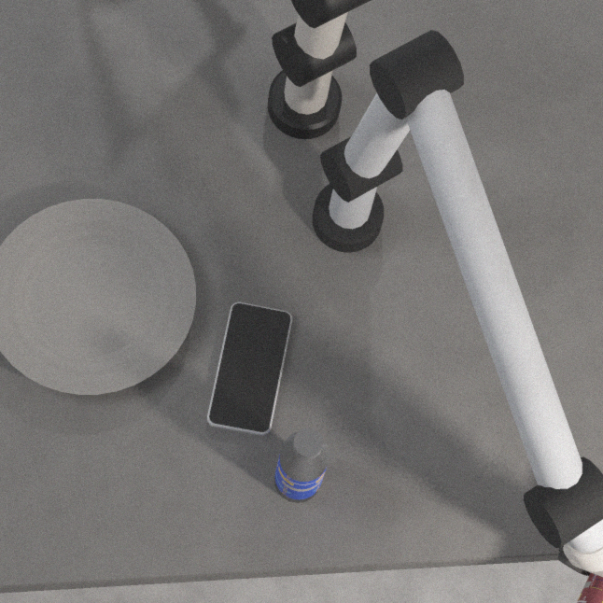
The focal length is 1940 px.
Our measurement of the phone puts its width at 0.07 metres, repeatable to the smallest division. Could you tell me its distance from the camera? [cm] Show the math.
True size = 7.0 cm (from the question)
Edge pixels: (219, 362), (281, 375)
Size in pixels = √((281 - 219)² + (375 - 362)²) = 63 px
Depth = focal length × true size / size in pixels = 1940 × 7.0 / 63 = 215.6 cm
